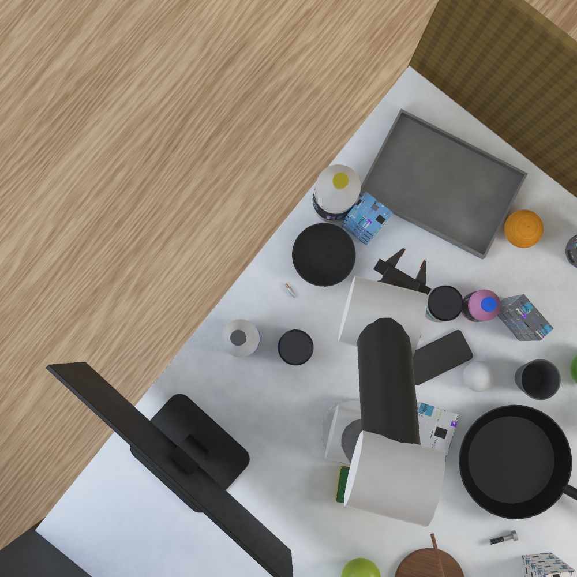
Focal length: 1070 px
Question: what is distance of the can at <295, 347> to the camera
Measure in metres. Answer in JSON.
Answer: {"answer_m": 2.19}

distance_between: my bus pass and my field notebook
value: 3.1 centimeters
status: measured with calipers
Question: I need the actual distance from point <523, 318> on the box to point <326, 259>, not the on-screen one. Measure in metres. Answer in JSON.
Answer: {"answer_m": 0.44}

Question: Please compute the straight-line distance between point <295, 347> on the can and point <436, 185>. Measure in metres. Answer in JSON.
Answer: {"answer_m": 0.48}

